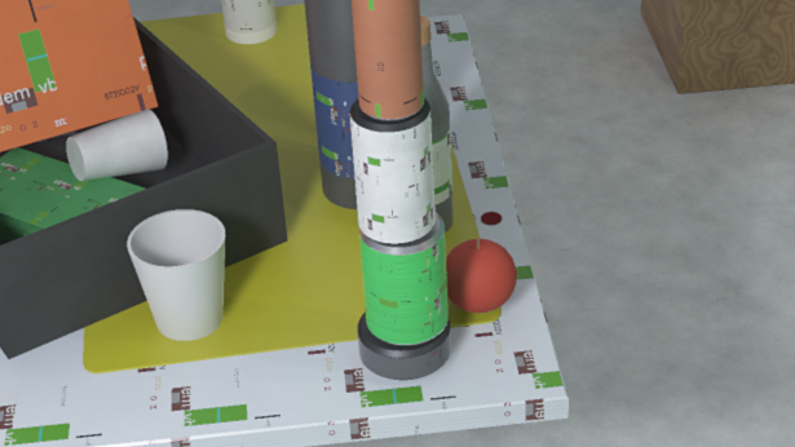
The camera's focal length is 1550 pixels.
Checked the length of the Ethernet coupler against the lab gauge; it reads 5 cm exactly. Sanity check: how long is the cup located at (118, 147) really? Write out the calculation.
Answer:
Distance from the camera ≈ 159.5 cm
Edges: (71, 163), (164, 136)
Size in pixels = √((164 - 71)² + (163 - 136)²) = 97 px
Real size = distance from the camera × size in pixels / focal length = 159.5 × 97 / 1550 = 10.0 cm
